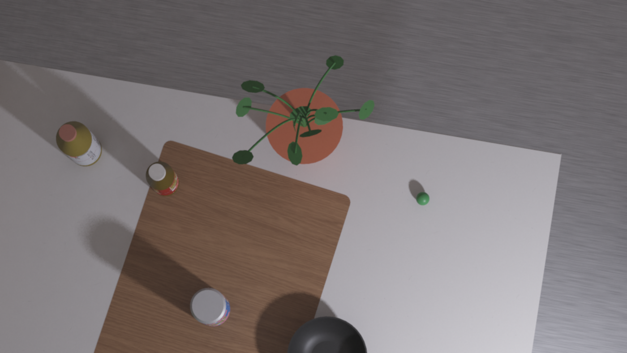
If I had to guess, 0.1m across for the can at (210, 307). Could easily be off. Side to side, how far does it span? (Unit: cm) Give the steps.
Depth ≈ 263.8 cm
Endpoints: (192, 297), (228, 315)
Apparent span = √((228 - 192)² + (315 - 297)²) = 40 px
Focal length ≈ 1430 px
Real span = depth · apparent span / focal length = 263.8 · 40 / 1430 = 7.4 cm
